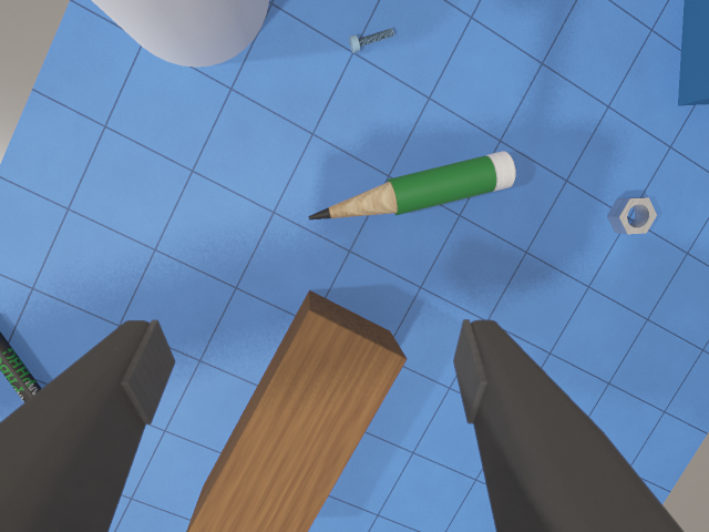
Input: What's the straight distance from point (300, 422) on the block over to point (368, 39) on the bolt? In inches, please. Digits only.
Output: 7.3
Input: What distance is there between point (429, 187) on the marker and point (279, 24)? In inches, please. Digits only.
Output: 4.2
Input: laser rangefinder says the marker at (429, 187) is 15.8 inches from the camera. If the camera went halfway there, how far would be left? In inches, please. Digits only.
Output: 7.9
